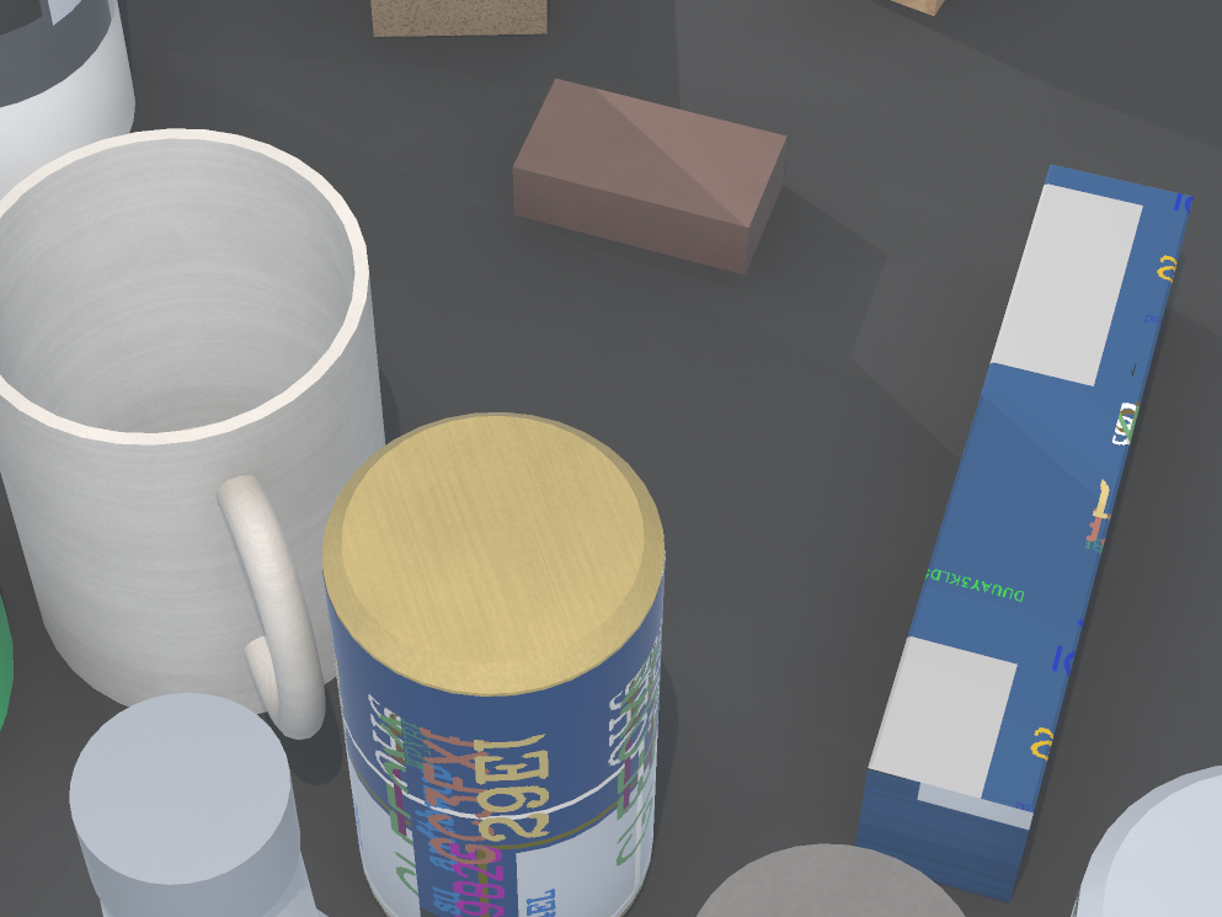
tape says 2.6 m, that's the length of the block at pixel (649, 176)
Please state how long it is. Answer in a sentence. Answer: I think there's been a mix-up: it looks like 2.6 inches, not 2.6 m.
